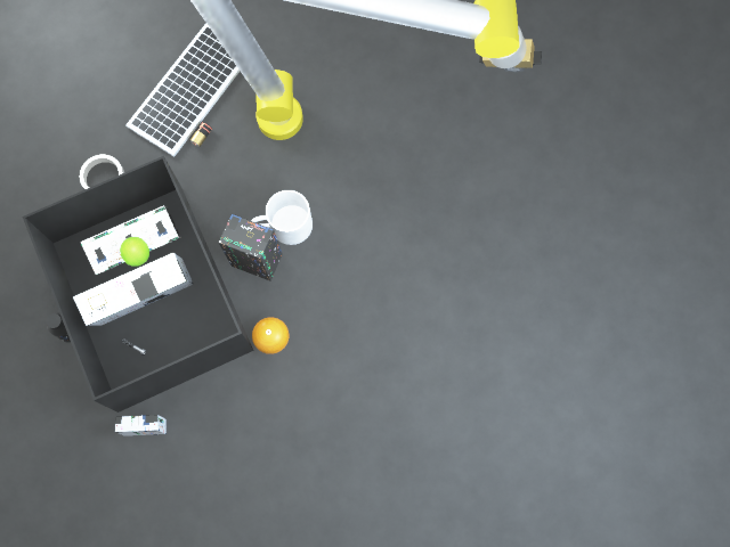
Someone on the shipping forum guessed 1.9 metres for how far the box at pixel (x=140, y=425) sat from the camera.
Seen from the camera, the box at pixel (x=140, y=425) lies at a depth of 1.88 metres.
